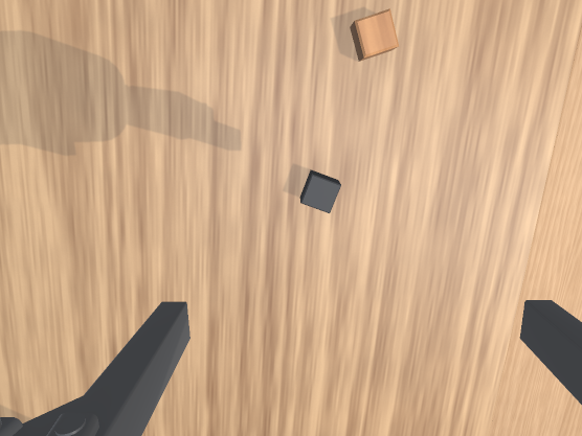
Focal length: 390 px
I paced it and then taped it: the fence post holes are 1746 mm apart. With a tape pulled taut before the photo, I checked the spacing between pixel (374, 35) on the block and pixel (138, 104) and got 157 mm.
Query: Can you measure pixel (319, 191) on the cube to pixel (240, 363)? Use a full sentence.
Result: A straight line from pixel (319, 191) on the cube to pixel (240, 363) would be 155 mm long.
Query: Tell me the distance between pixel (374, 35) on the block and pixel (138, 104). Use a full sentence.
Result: As the crow flies, pixel (374, 35) on the block to pixel (138, 104) is 157 mm.
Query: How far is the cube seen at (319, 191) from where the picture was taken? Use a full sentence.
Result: The cube seen at (319, 191) is at a depth of 255 mm.
